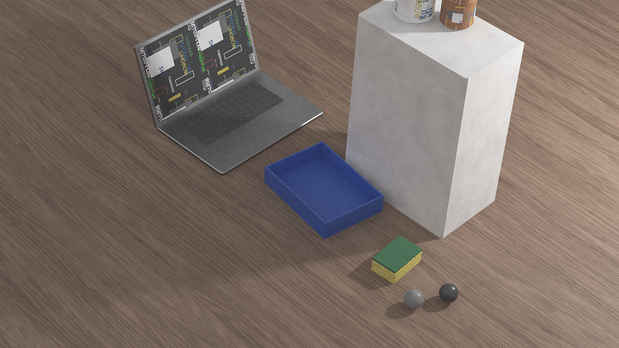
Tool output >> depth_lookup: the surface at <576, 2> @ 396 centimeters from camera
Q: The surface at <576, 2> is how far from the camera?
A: 396 centimeters
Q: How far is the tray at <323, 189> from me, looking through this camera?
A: 330 centimeters
